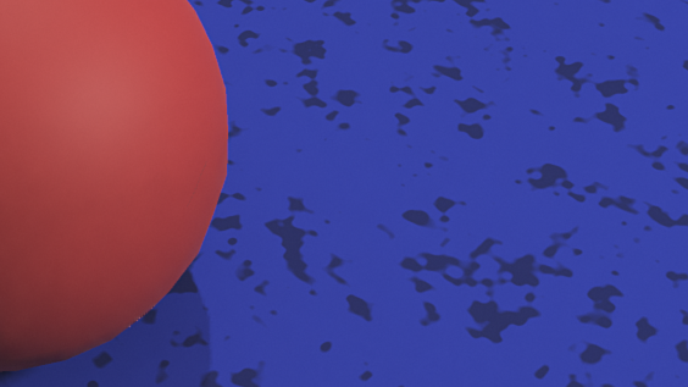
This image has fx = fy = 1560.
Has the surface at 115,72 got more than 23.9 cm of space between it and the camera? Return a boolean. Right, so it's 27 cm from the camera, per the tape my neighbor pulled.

true

